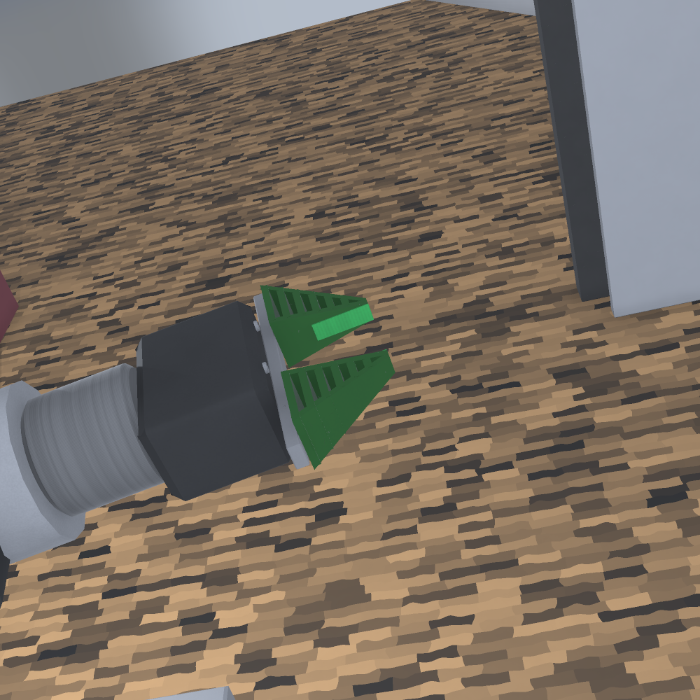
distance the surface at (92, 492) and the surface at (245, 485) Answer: around 167 cm
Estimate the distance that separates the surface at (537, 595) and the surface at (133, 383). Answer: around 135 cm
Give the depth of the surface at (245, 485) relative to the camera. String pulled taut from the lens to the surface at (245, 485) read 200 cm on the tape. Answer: 200 cm
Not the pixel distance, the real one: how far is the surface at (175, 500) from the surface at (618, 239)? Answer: around 104 cm
